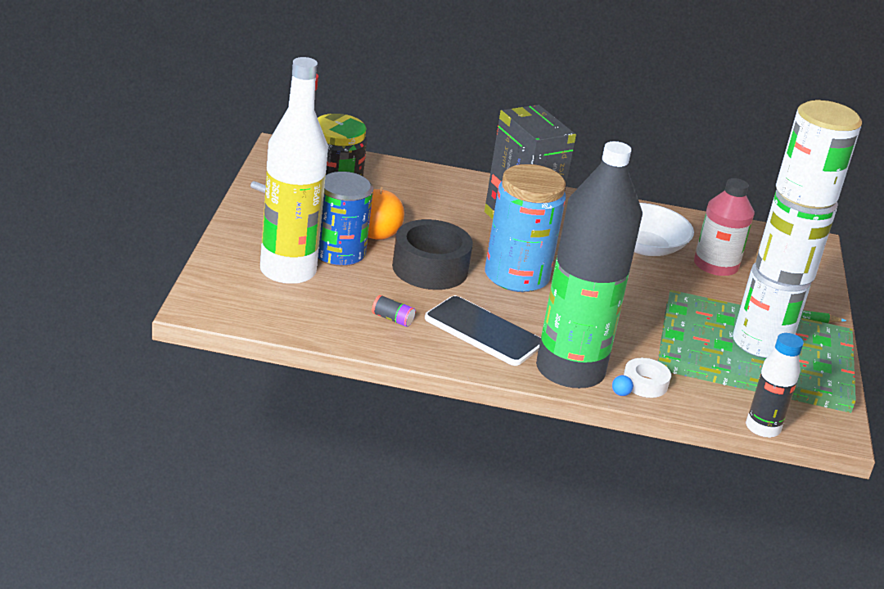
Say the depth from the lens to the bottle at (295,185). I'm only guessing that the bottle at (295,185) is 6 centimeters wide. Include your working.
Real size ~ 7.4 cm
Edge pixels: (267, 167), (325, 172)
Size in the image = sqrt((325 - 267)**2 + (172 - 167)**2) = 58 px
Focal length ~ 1470 px
Distance from the camera = focal length * real size / size in the image = 1470 * 7.4 / 58 = 187.6 cm
